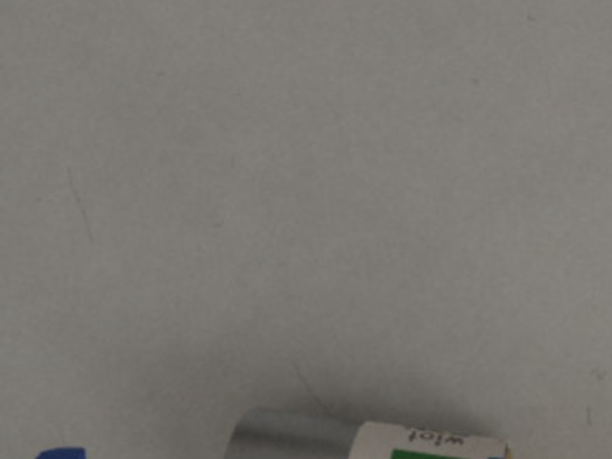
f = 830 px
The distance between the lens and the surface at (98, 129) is 193 millimetres.
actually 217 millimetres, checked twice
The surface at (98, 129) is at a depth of 217 millimetres.
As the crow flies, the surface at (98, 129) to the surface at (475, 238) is 101 millimetres.
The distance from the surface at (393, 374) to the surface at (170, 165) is 76 millimetres.
